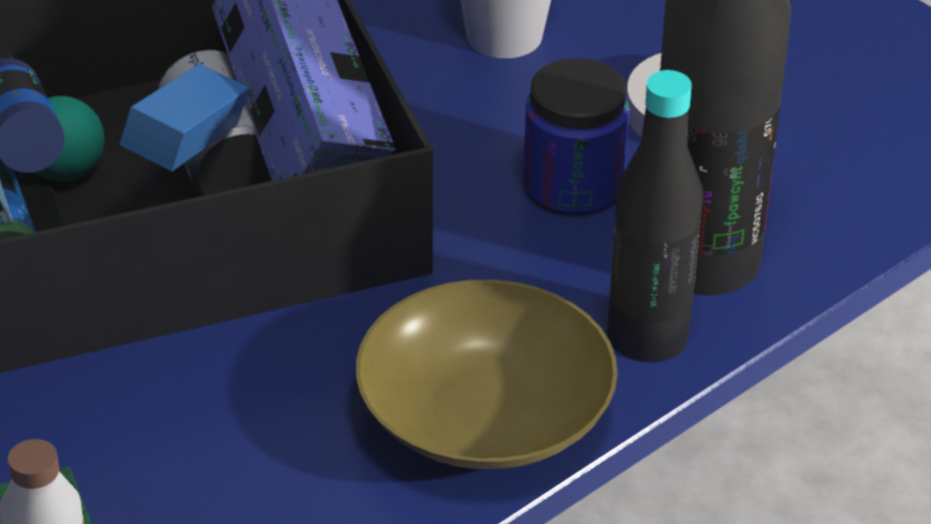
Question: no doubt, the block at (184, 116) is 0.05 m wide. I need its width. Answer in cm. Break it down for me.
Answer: True size: about 5.0 cm (your figure)
So the width is 5.0 cm.
